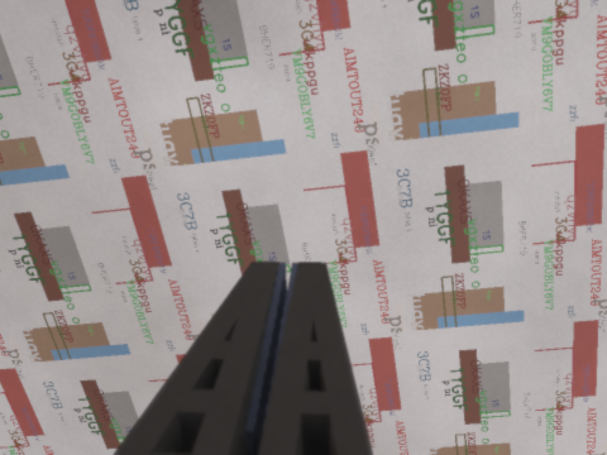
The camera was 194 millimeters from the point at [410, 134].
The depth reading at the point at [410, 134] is 194 millimeters.
